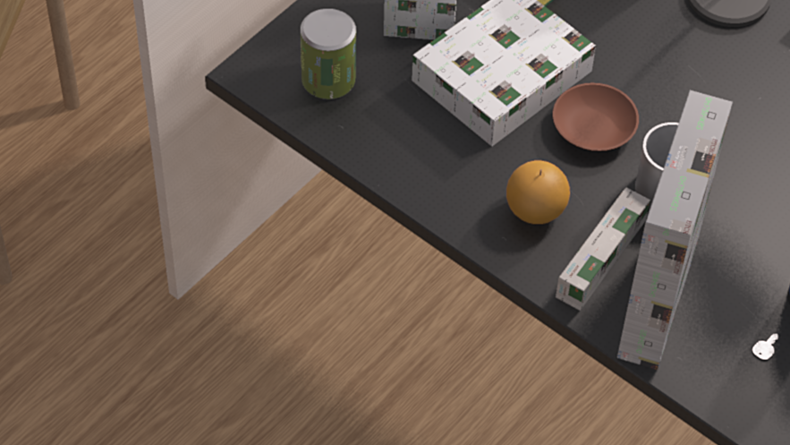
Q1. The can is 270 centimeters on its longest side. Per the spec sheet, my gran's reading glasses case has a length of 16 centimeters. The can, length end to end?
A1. About 12 centimeters, going by the photo. Is 270 centimeters a typo?

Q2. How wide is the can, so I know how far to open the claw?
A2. 7 centimeters.

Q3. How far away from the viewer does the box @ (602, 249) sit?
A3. 256 centimeters.

